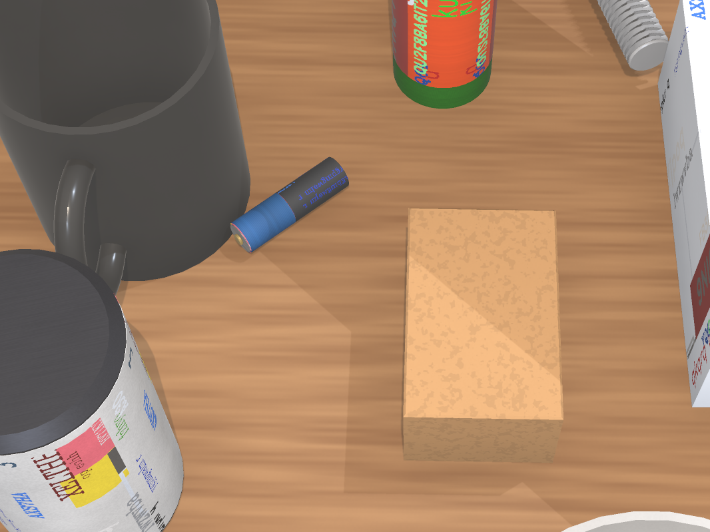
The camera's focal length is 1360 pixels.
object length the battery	5.2 cm
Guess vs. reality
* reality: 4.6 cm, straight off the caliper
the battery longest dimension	4.6 cm
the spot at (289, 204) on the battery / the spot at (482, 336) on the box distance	9.6 cm
